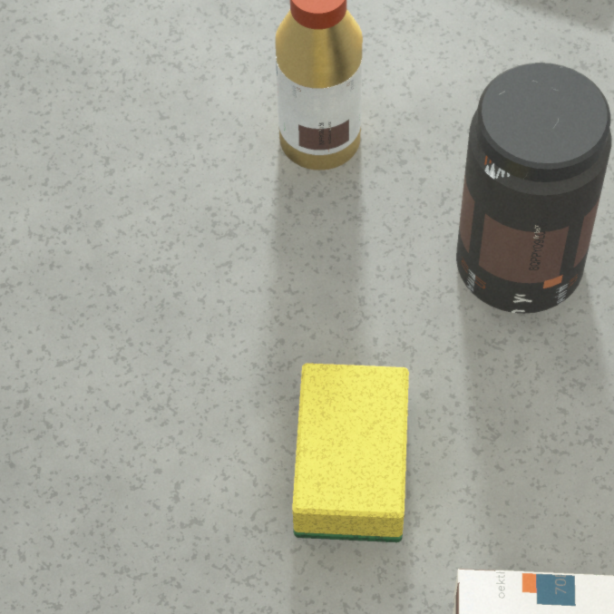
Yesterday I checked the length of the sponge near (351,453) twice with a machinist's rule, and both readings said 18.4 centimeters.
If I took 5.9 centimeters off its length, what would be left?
12.5 centimeters
